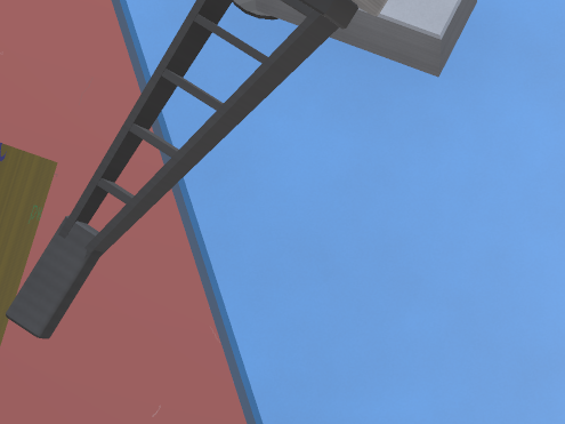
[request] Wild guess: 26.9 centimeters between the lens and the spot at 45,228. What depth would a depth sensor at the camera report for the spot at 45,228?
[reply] 171.5 centimeters
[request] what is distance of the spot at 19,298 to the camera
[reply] 61.8 centimeters
